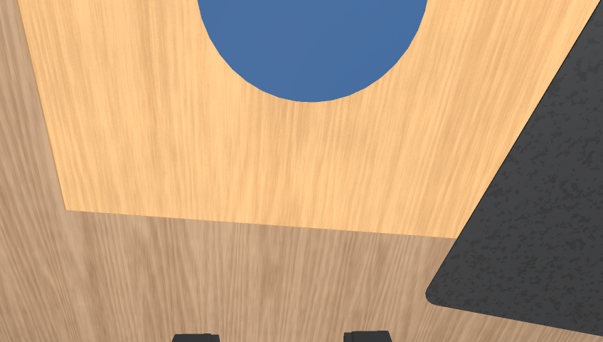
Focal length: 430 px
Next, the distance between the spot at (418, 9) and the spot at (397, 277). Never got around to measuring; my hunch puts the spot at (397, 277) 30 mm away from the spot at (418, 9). The segment joining the spot at (418, 9) and the spot at (397, 277) has a length of 1004 mm.
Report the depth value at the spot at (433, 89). Measured from the camera, the spot at (433, 89) is 183 mm away.
